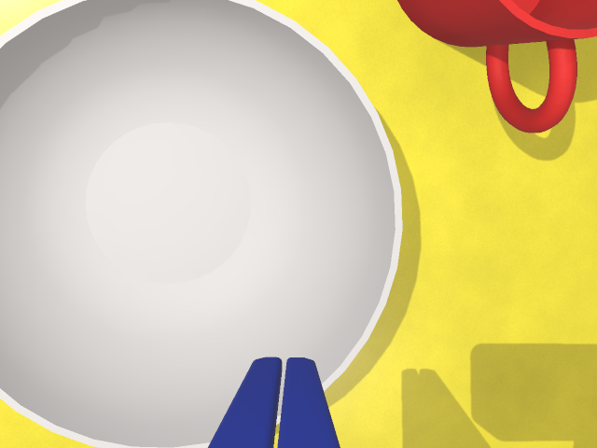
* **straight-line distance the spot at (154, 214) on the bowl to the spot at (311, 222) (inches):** 2.8
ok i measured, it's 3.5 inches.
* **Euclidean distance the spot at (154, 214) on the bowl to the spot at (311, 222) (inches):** 3.5
